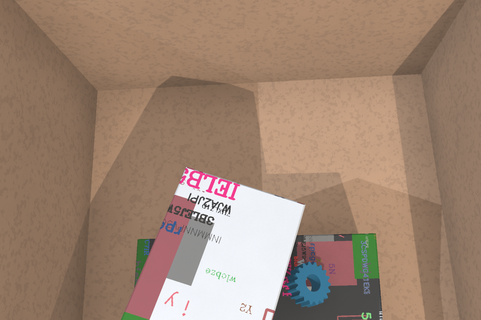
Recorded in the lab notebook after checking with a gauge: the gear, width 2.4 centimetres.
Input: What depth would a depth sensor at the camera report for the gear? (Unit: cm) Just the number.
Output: 26.6
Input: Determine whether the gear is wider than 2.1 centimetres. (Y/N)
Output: Y
